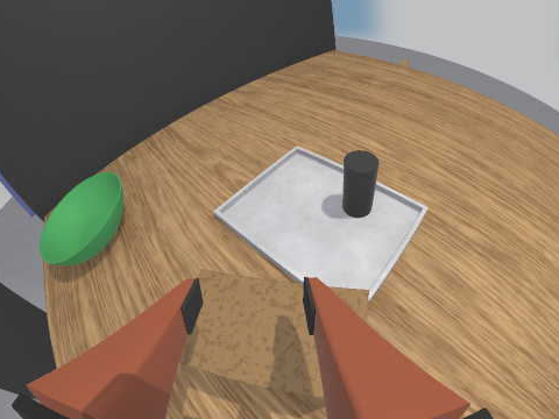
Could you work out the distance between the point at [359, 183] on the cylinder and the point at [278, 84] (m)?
0.448
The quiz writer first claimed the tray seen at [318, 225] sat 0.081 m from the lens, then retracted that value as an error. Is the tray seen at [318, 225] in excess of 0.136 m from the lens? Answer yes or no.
yes
